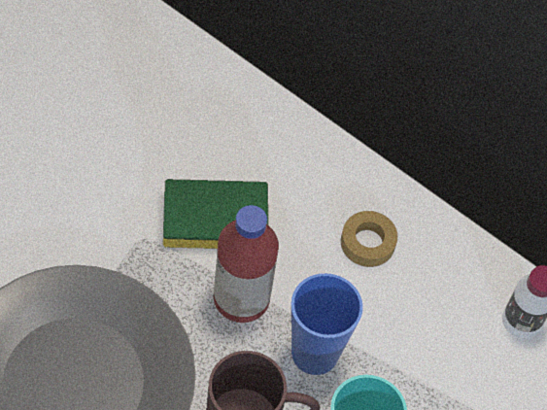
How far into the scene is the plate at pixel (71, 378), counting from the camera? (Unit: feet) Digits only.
4.7
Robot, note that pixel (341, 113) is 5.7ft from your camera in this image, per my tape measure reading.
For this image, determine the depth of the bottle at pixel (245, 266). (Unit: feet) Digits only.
4.1
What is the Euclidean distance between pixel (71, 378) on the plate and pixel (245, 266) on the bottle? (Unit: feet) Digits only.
0.7
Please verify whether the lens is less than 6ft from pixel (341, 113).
yes
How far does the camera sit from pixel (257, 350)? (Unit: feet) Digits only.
4.4
